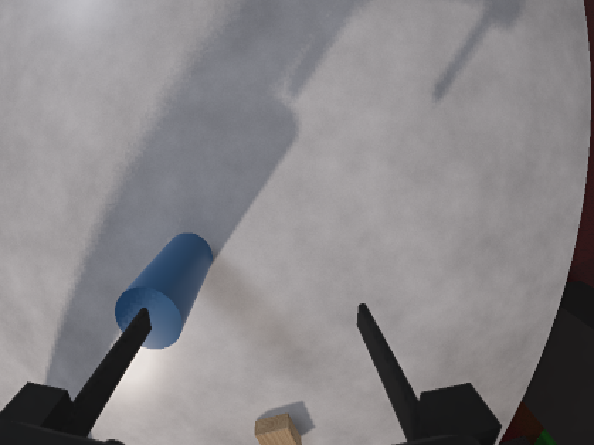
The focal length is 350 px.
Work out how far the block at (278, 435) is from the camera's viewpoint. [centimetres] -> 24.9 cm
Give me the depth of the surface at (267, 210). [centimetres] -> 22.3 cm
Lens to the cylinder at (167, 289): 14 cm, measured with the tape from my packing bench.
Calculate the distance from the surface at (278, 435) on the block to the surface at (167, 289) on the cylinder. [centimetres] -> 17.9 cm
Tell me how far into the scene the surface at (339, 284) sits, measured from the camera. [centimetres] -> 23.2 cm
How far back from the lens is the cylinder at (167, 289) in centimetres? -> 14 cm
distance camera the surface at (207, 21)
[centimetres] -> 18.5 cm
